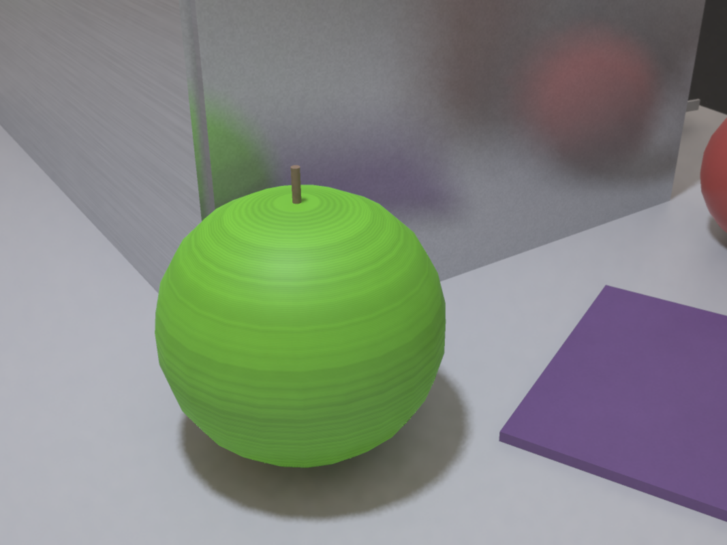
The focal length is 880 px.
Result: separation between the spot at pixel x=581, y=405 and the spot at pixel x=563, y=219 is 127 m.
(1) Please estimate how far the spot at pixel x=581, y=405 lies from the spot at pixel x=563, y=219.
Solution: I think there's been a mix-up: it looks like 127 millimetres, not 127 m.
